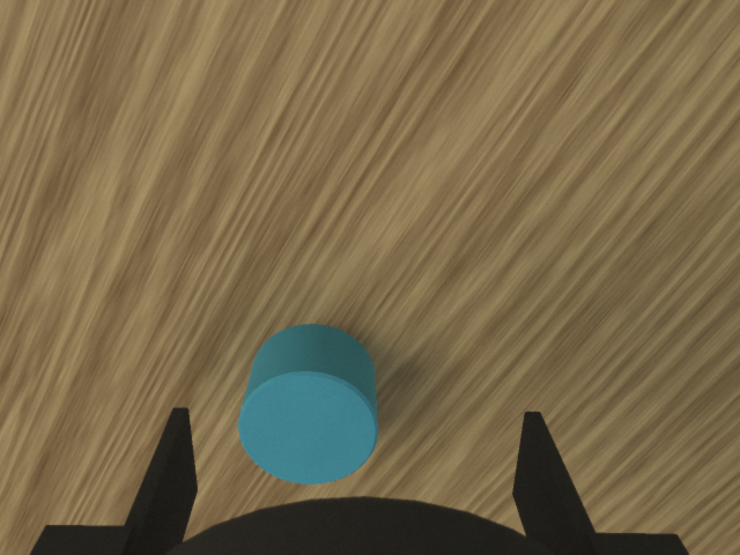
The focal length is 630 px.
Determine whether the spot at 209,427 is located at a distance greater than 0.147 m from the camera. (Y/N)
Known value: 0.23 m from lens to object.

Y

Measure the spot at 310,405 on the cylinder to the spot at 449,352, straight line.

0.055 m

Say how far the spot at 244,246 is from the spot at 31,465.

0.127 m

